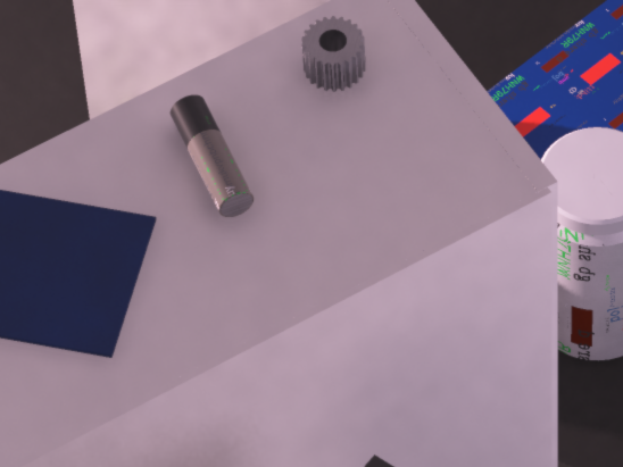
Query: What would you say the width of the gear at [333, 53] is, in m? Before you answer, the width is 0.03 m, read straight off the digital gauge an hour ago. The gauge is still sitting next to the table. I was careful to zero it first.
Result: 0.03 m.
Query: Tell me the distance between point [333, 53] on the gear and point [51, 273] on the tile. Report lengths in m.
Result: About 0.18 m.
